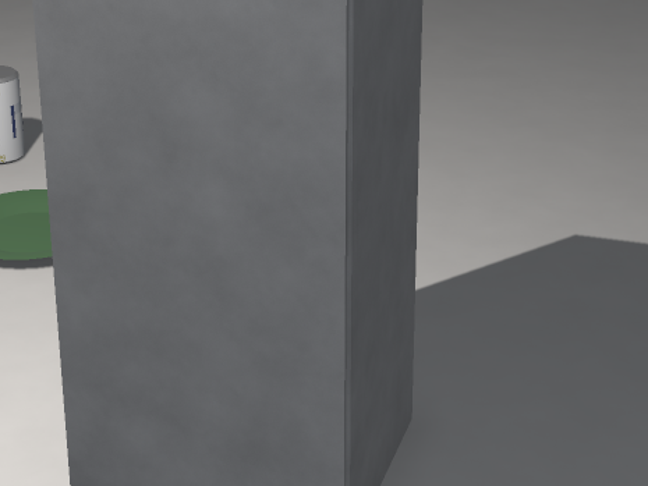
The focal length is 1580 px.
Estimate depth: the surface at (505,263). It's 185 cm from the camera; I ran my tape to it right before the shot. 185 cm
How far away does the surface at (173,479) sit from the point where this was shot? 137 cm
